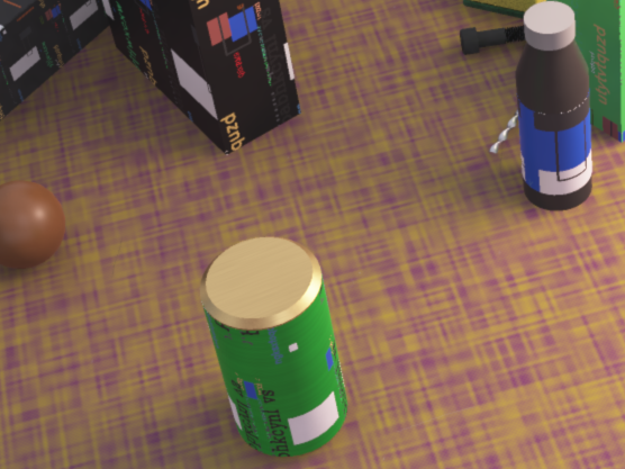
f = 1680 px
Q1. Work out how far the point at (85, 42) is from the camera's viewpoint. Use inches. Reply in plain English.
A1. Around 49.1 in.

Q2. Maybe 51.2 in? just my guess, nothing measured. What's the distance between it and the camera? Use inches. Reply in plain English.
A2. The camera is 49.1 in from the point at (85, 42).

